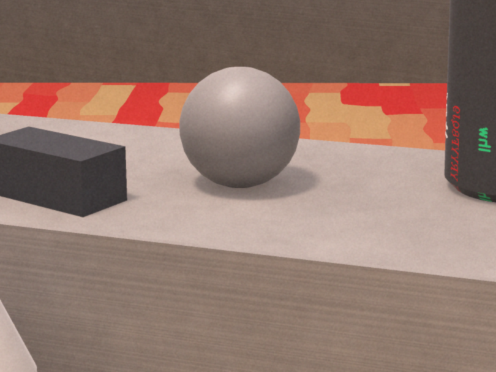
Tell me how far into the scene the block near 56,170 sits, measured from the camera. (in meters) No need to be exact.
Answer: I'd say 0.69 m.
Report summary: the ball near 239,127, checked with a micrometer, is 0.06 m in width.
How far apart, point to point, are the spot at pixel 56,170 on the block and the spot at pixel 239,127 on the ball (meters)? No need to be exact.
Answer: It comes to 0.09 m.
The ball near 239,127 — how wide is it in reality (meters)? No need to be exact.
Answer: From what you told me, 0.06 m.
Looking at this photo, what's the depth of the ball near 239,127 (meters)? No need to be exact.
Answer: The depth is 0.64 m.
